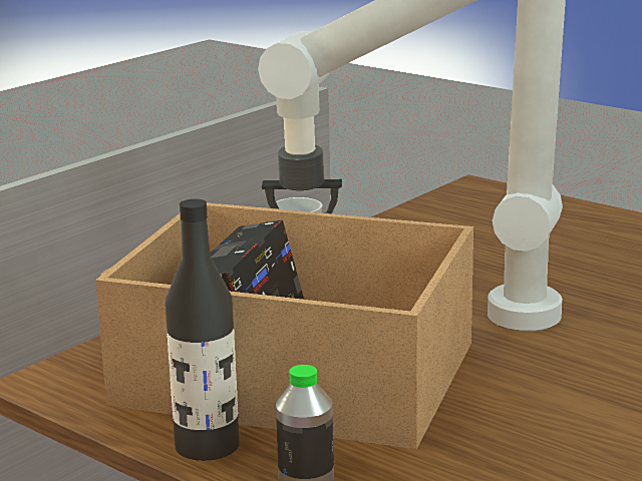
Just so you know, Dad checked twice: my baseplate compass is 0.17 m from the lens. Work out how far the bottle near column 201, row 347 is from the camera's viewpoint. 1.47 m
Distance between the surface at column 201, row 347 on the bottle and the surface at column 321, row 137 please 1.28 m
